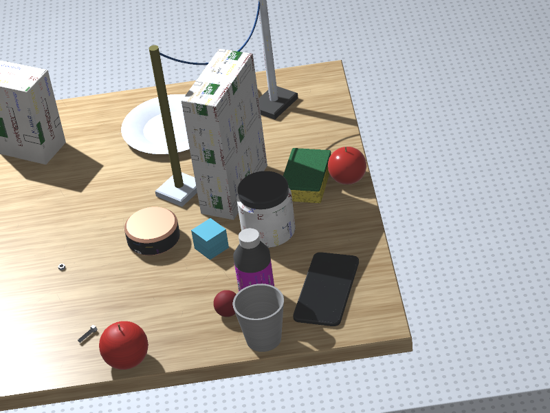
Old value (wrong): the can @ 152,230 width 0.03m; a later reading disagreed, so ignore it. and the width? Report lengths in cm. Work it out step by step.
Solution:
Depth ≈ 215.3 cm
Endpoints: (126, 237), (178, 225)
Apparent size = √((178 − 126)² + (237 − 225)²) = 53 px
Focal length ≈ 1370 px
Real size = depth × apparent size / focal length = 215.3 × 53 / 1370 = 8.3 cm
